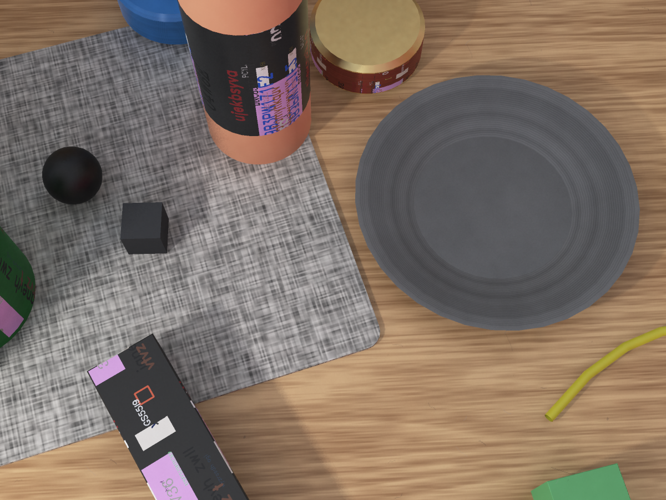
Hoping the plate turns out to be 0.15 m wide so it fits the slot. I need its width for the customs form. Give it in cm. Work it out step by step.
Distance ≈ 58.8 cm
Endpoints: (369, 139), (625, 267)
Apparent span = √((625 - 369)² + (267 - 139)²) = 286 px
Focal length ≈ 860 px
Physical span = distance · apparent span / focal length = 58.8 · 286 / 860 = 19.6 cm
